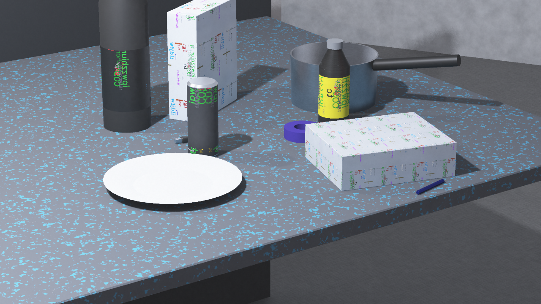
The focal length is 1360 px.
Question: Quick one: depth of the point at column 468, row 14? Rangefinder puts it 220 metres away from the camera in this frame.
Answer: It looks closer to 5.53 metres, so I'd double-check that 220 metres.

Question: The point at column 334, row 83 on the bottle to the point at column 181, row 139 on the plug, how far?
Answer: roughly 0.3 metres

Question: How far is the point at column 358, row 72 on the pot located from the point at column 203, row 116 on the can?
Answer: roughly 0.38 metres

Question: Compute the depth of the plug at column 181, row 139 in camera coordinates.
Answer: roughly 2.41 metres

